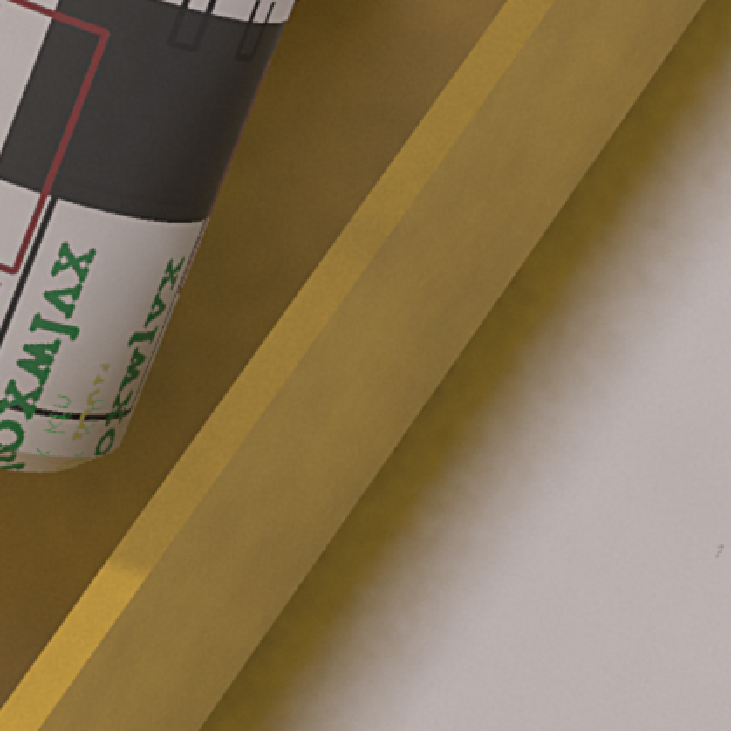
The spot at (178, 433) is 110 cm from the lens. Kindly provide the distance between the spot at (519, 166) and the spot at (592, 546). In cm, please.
Roughly 9.9 cm
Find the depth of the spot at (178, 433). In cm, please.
110 cm
